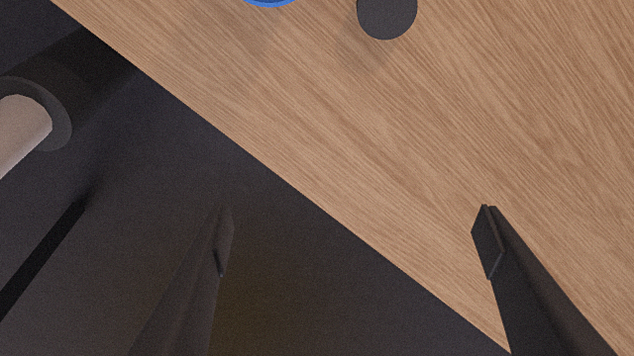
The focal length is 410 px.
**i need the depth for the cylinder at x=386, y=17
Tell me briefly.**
Roughly 35.7 cm.

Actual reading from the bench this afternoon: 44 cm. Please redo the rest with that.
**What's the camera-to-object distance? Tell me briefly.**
I'll go with the given 44 cm.

